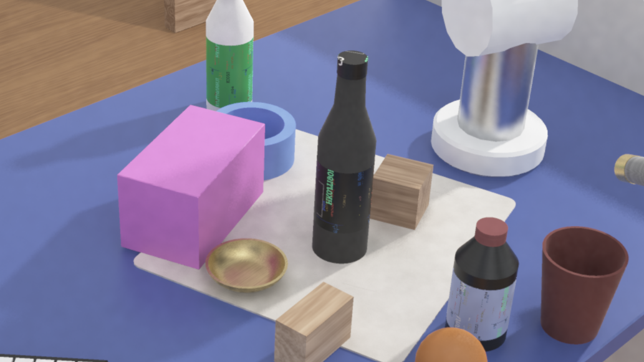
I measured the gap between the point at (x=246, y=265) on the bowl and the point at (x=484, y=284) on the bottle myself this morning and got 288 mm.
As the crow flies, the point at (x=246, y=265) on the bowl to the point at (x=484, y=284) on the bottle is 288 mm.
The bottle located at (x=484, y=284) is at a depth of 1183 mm.
